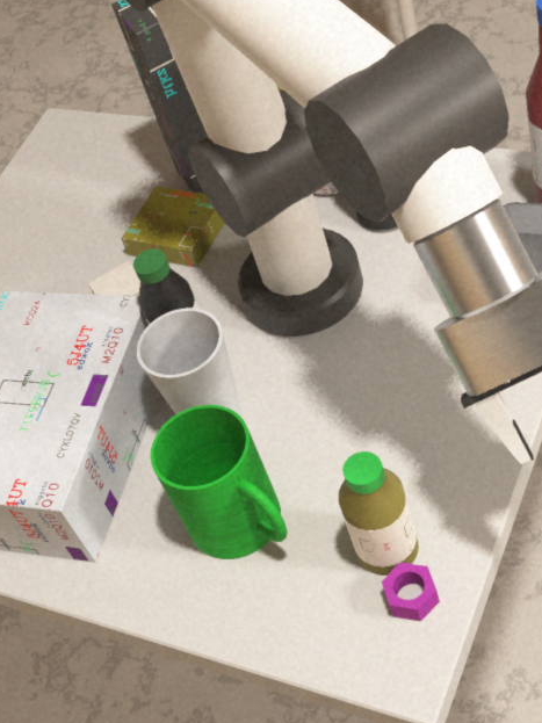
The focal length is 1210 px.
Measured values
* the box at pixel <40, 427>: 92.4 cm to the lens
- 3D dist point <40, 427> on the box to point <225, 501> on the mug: 17.3 cm.
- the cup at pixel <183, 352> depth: 96.7 cm.
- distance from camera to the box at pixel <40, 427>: 92.4 cm.
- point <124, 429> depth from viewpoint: 96 cm.
